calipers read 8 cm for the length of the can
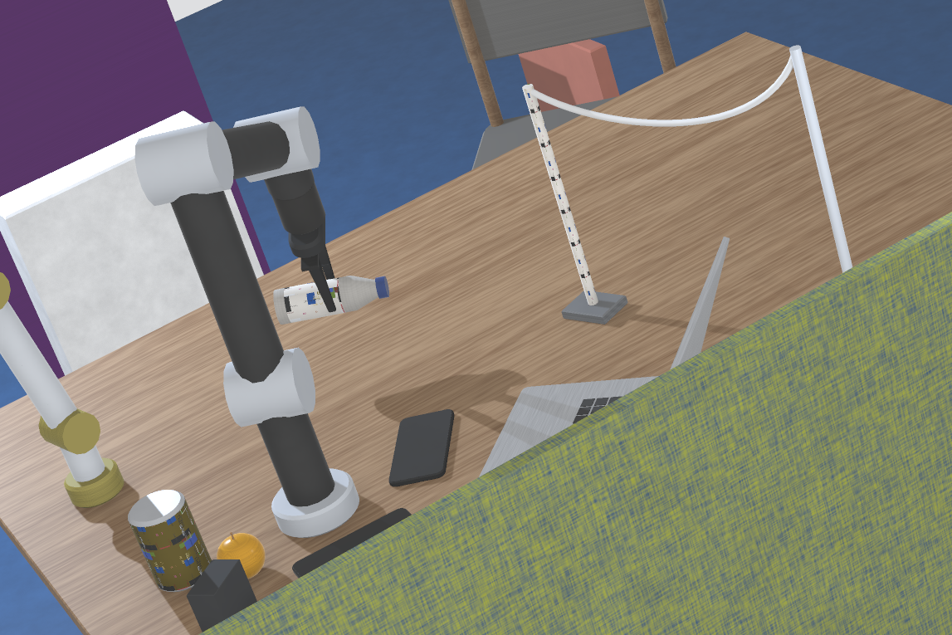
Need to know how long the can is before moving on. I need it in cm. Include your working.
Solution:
Physical size = 8.0 cm (as stated)
Answer: 8.0 cm
